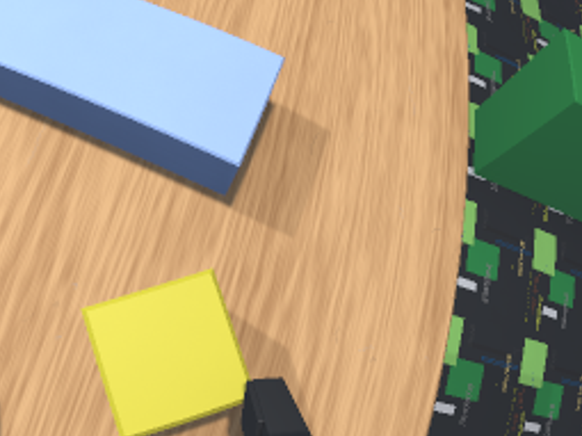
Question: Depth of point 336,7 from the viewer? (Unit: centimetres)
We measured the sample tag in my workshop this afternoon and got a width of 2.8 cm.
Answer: 23.3 cm

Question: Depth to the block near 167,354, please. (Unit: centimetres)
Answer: 13.2 cm

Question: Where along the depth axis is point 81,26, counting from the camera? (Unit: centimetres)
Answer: 16.2 cm

